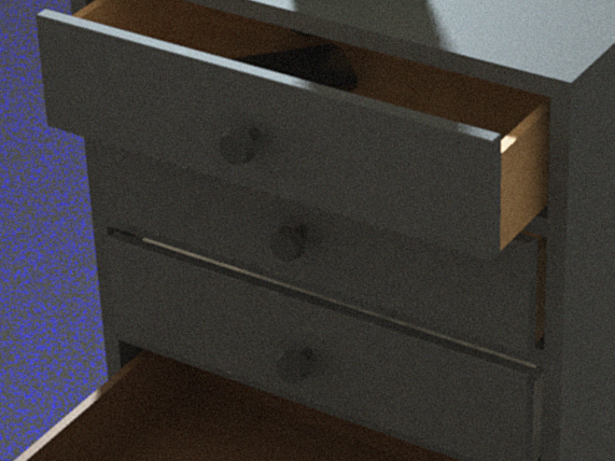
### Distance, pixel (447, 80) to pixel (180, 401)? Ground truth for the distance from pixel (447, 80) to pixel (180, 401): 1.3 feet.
1.3 feet

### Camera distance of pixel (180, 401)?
roughly 6.2 feet

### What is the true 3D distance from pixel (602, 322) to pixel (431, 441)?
roughly 0.5 feet

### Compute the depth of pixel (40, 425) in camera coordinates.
roughly 11.7 feet

